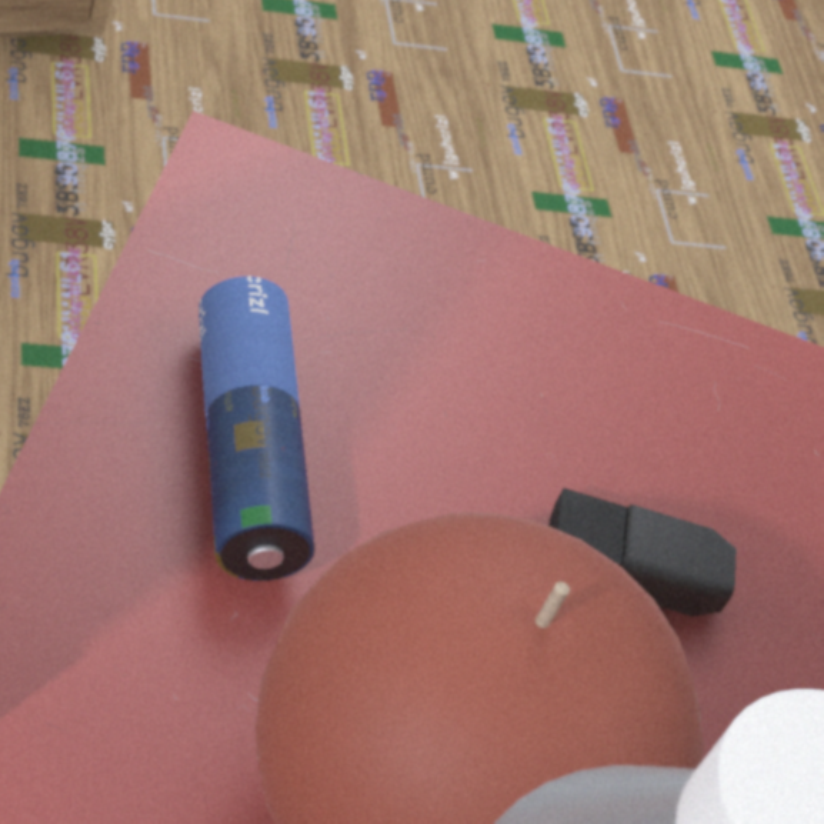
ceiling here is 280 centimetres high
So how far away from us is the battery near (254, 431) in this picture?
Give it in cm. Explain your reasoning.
Physical size ~ 2.0 cm
Edges: (208, 433), (300, 423)
Size in the image = sqrt((300 - 208)**2 + (433 - 423)**2) = 93 px
Focal length ~ 2000 px
Distance = focal length * physical size / size in the image = 2000 * 2.0 / 93 = 43.0 cm
